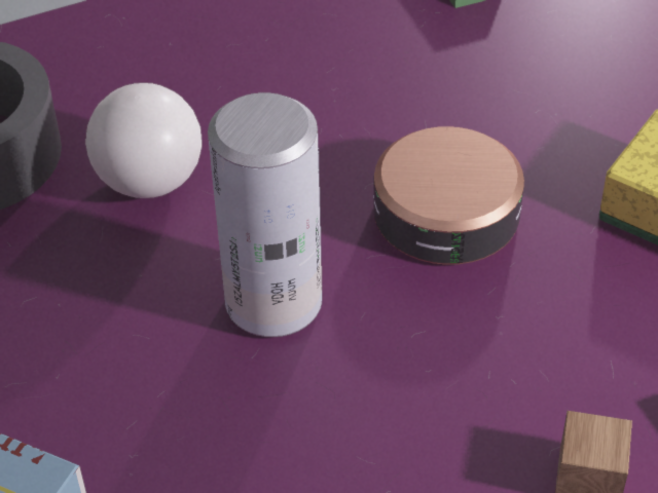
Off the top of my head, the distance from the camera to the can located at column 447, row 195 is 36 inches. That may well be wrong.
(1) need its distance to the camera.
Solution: 30.9 inches
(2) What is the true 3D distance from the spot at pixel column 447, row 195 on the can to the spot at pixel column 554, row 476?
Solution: 6.8 inches
